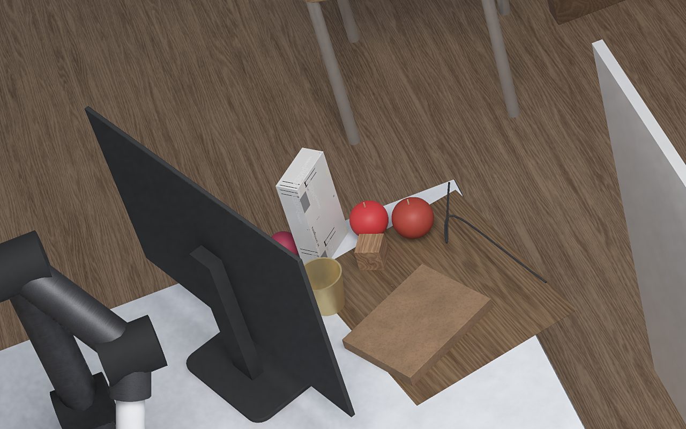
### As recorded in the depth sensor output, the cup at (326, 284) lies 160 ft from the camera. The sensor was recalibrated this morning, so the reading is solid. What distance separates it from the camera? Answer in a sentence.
That 160 ft doesn't fit this picture. I'd estimate 12 ft.

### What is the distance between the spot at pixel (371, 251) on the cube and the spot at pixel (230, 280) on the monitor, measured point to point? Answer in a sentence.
My estimate is 1.1 ft.

